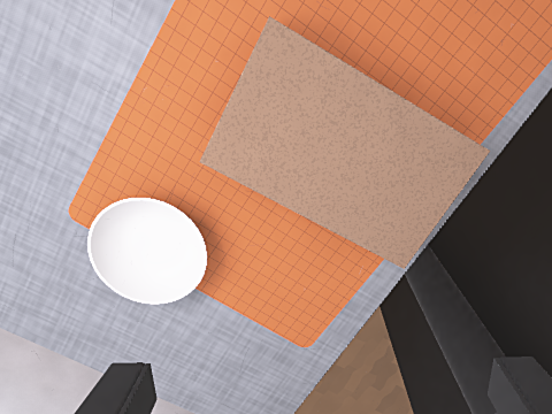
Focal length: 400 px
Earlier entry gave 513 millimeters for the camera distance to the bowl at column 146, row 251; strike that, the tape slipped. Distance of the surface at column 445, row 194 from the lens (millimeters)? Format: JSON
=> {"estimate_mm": 379}
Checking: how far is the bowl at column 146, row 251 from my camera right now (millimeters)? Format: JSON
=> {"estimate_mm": 483}
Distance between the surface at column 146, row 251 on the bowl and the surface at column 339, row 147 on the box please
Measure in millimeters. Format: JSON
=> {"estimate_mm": 265}
